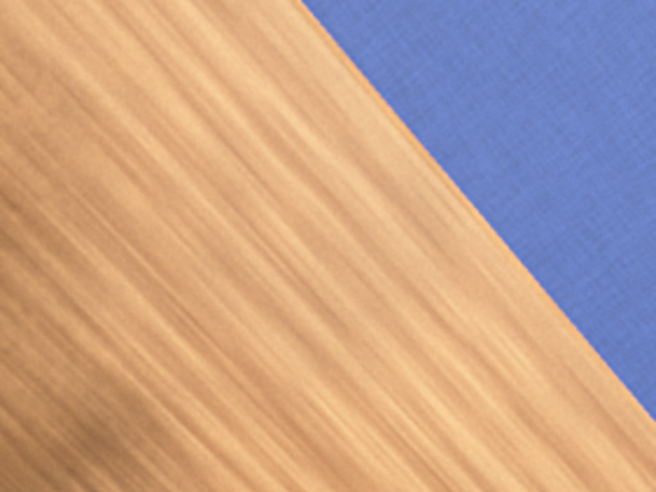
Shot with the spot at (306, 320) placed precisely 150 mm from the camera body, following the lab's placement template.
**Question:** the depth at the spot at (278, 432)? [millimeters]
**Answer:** 154

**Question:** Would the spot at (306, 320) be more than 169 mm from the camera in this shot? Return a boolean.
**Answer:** false

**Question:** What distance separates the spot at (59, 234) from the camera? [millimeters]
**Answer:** 147

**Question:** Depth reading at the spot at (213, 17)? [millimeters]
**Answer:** 140

